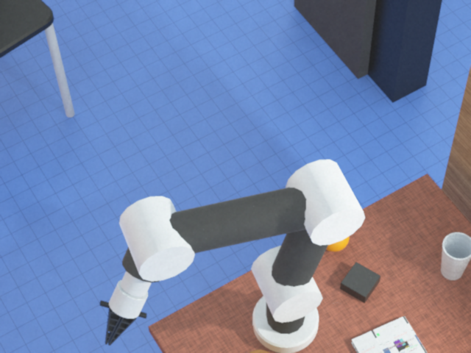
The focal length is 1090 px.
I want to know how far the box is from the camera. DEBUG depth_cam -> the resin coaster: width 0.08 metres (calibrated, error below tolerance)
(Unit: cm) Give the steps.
Real size ≈ 6.6 cm
Endpoints: (346, 274), (373, 289)
Size in the image = √((373 - 346)² + (289 - 274)²) = 31 px
Depth = focal length × real size / size in the image = 1090 × 6.6 / 31 = 232.1 cm
